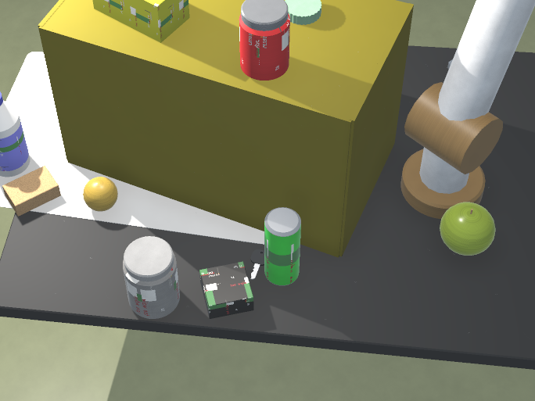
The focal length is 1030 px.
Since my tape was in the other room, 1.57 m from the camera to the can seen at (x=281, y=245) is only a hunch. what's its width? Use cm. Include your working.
Distance from the camera ~ 150.8 cm
Opposite edges: (264, 246), (299, 246)
Apparent size = 299 - 264 = 35 px
Actual size = distance from the camera * apparent size / focal length = 150.8 * 35 / 1030 = 5.1 cm
